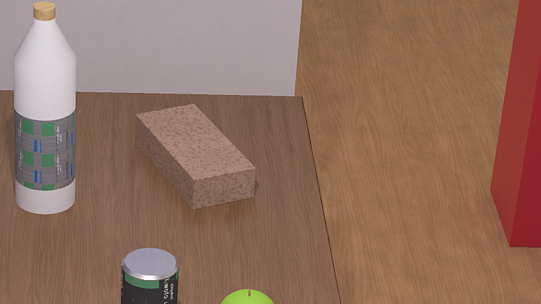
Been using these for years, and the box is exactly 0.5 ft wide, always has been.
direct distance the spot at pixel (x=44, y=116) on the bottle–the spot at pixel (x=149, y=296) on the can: 1.6 ft
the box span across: 0.5 ft
